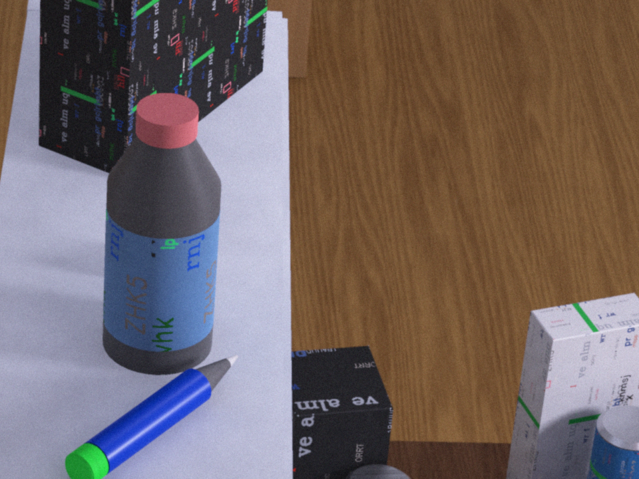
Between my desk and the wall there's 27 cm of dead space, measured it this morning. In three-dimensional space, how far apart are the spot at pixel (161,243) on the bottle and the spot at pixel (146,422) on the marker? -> 9 cm
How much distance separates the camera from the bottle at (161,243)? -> 122 cm
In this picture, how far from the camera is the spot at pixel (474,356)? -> 344 cm
